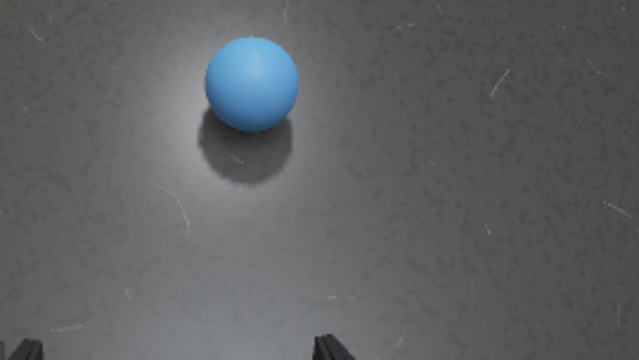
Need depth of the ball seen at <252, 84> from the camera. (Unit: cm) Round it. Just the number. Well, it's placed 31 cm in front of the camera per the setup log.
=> 31
